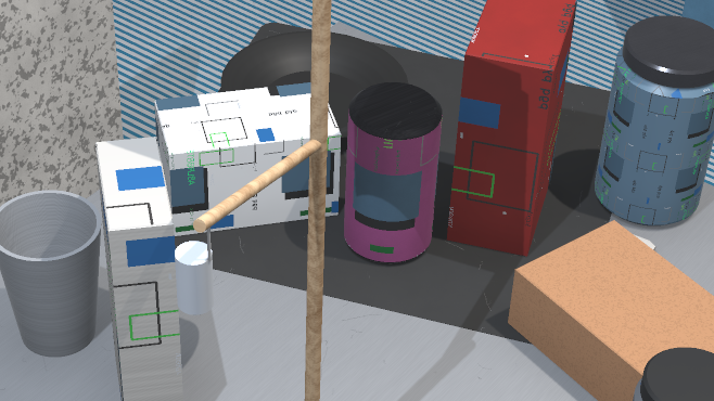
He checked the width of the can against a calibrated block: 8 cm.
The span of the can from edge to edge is 8 cm.
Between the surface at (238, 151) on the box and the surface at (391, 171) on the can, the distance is 15 cm.
